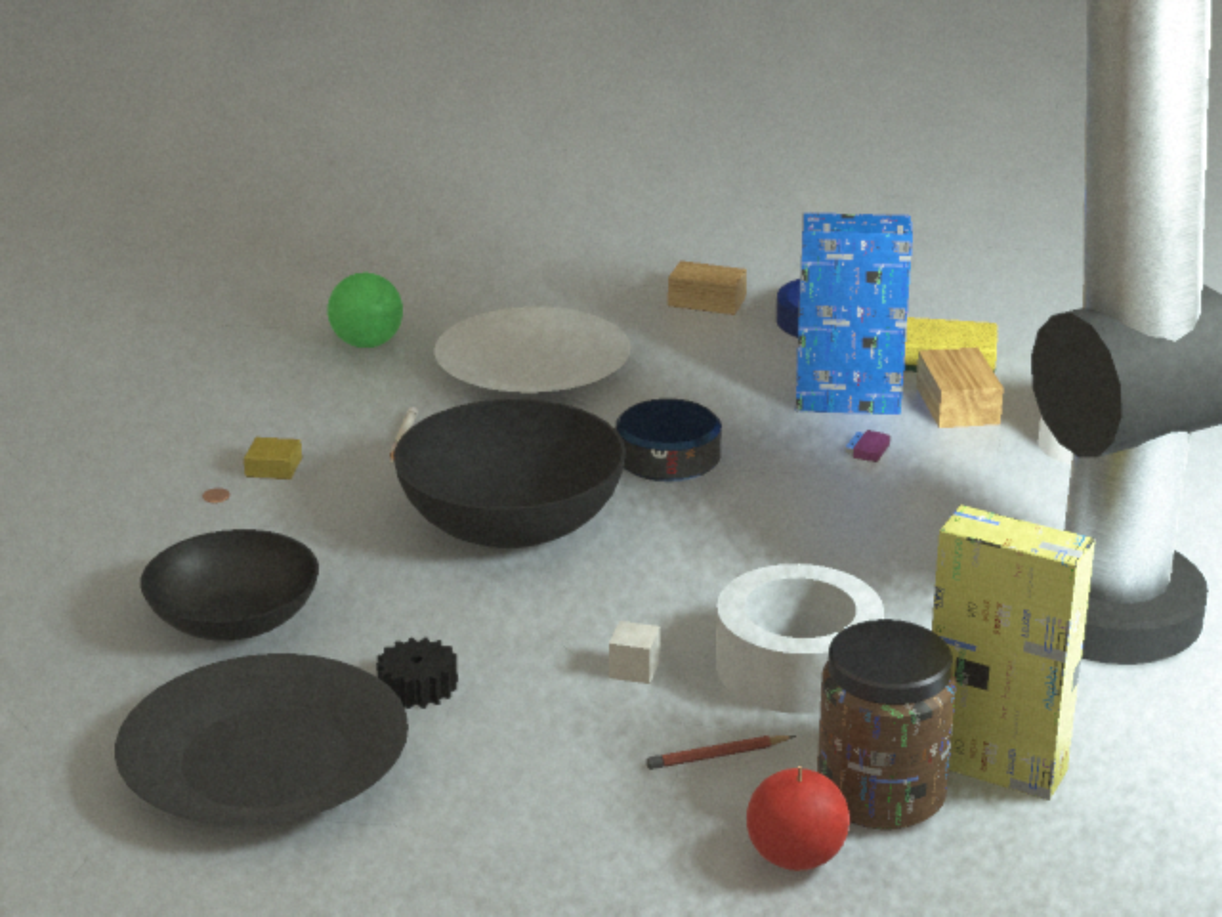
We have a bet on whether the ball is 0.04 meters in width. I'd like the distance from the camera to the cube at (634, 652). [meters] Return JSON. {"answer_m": 1.49}
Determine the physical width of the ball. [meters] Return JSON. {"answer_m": 0.06}
